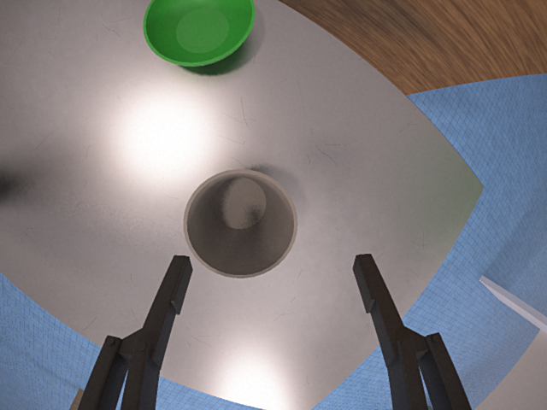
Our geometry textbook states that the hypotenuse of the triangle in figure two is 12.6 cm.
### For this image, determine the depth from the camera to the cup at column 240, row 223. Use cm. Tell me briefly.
It's 28.3 cm away.

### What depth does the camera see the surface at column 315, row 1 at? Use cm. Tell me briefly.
Around 54.7 cm.

